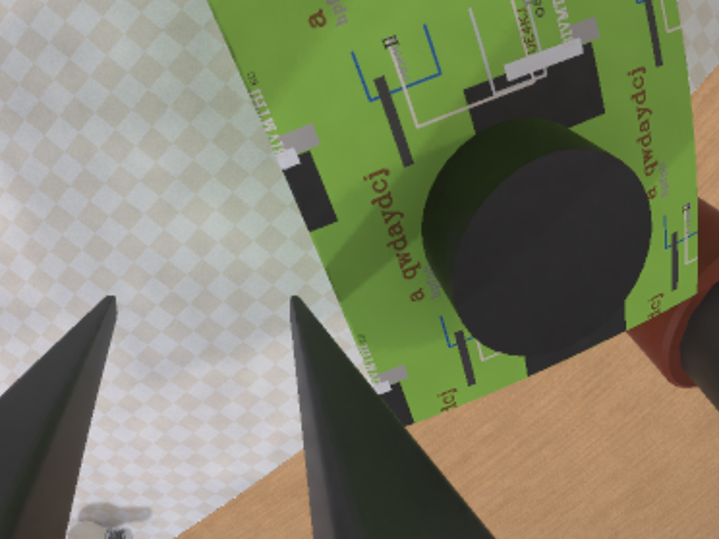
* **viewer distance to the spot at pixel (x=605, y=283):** 128 millimeters
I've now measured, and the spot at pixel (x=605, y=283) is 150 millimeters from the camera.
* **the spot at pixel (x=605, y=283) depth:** 150 millimeters
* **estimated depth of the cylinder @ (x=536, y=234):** 138 millimeters
